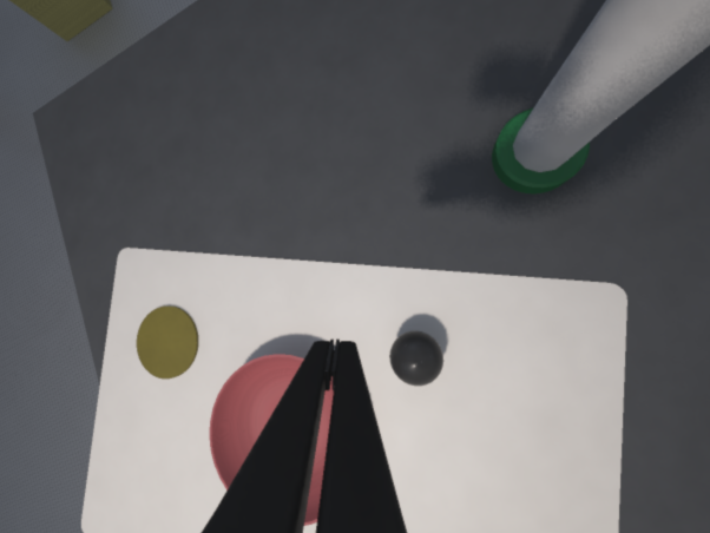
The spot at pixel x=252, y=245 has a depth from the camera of 38.3 cm.
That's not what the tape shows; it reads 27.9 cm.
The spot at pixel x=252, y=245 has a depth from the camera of 27.9 cm.
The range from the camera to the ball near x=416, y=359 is 19.5 cm.
